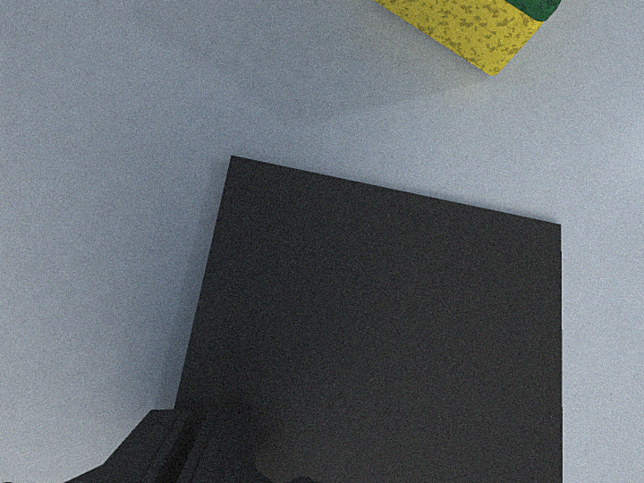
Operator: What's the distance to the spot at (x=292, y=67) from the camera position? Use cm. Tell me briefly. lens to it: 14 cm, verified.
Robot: The scene depth at the spot at (x=292, y=67) is 14 cm.
